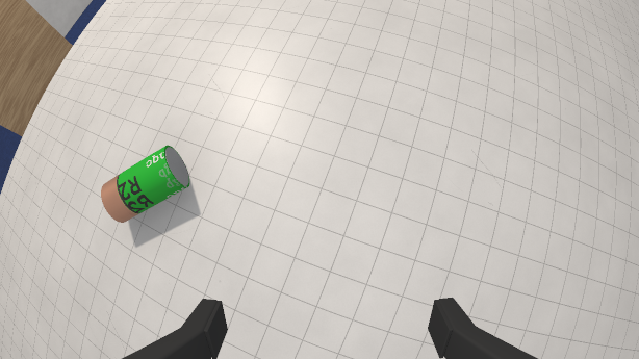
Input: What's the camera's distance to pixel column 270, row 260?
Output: 0.188m
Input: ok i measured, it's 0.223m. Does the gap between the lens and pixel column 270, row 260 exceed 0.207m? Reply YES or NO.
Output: YES
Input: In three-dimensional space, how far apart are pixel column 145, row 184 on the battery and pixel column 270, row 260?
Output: 0.114m
